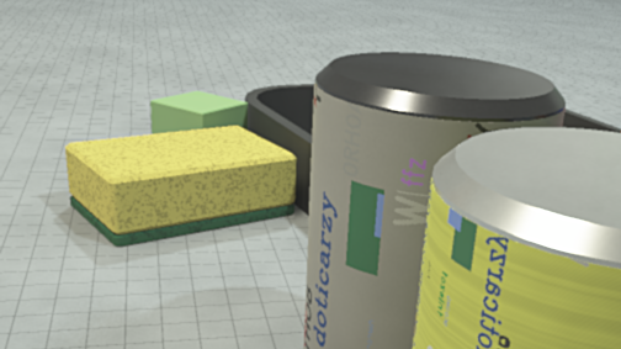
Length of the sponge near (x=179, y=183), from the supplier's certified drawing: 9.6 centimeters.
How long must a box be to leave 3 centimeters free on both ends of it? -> 15.6 centimeters
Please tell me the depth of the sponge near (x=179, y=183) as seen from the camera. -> Approximately 31.5 centimeters
